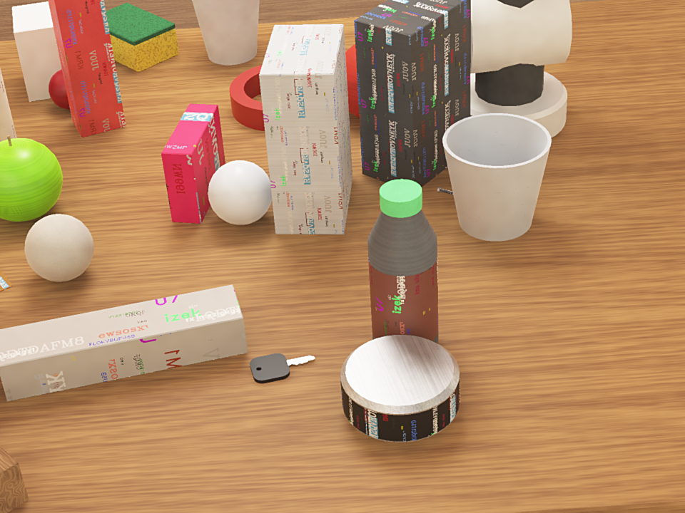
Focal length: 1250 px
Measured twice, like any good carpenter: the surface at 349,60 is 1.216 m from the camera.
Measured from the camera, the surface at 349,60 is 1.216 m away.
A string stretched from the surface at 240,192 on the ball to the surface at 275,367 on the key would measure 0.193 m.
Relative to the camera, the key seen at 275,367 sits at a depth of 0.95 m.
